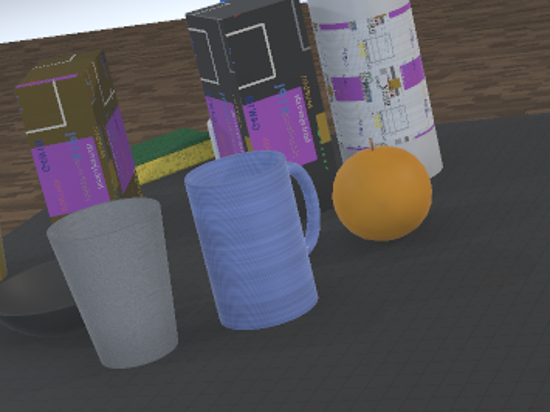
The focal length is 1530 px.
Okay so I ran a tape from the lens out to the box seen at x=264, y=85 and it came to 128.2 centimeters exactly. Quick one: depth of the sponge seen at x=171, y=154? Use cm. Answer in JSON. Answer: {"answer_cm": 155.3}
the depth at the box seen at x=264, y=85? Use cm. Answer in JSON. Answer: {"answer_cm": 128.2}
